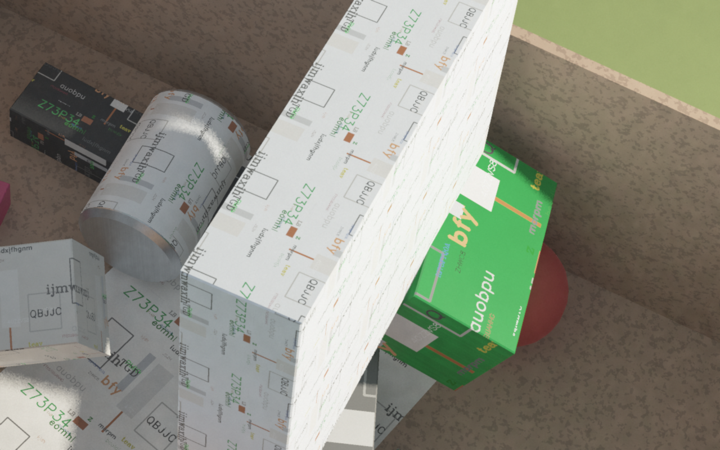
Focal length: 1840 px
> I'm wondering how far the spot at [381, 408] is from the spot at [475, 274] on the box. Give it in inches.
approx 6.1 inches
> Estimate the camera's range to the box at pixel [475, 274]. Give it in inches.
42.6 inches.
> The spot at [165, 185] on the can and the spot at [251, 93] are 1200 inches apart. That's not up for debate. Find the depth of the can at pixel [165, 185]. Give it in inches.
I'd say 46 inches.
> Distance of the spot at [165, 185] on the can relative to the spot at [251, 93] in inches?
I think there's been a mix-up: it looks like 4.7 inches, not 1200 inches.
